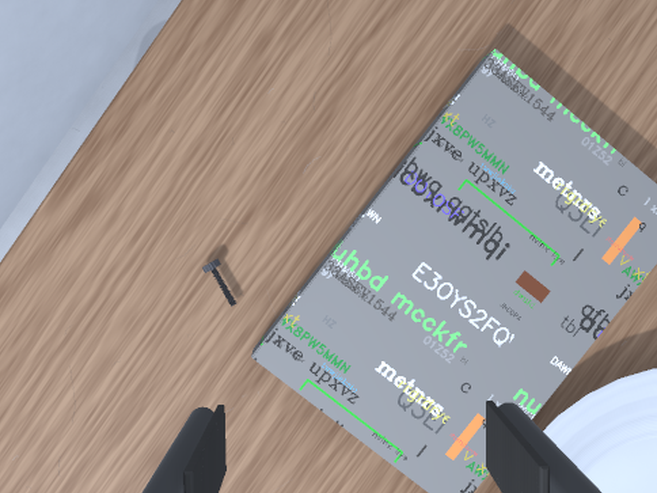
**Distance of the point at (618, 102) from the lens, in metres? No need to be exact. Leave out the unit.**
0.39

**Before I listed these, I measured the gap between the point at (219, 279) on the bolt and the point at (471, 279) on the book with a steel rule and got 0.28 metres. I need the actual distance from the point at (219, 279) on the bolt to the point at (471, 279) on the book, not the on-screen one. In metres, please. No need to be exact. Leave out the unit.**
0.28

